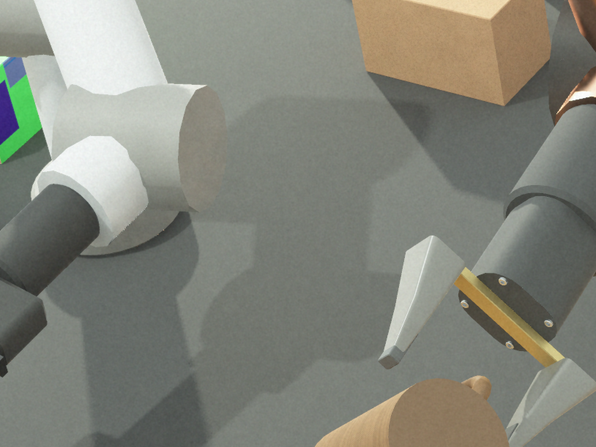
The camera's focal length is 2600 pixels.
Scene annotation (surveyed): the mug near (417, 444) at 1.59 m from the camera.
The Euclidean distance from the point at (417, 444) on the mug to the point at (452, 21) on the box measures 0.92 m.
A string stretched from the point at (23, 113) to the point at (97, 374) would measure 0.39 m.
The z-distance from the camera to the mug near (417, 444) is 1.59 m.
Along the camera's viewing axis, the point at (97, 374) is 2.27 m out.
